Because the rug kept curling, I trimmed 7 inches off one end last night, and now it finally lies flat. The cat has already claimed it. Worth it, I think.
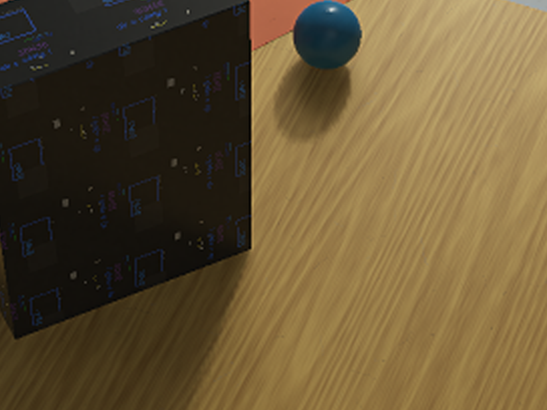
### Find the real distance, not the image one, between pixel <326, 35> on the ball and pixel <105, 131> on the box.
Roughly 9 inches

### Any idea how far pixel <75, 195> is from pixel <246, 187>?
Roughly 4 inches

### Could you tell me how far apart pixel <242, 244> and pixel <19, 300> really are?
Roughly 6 inches

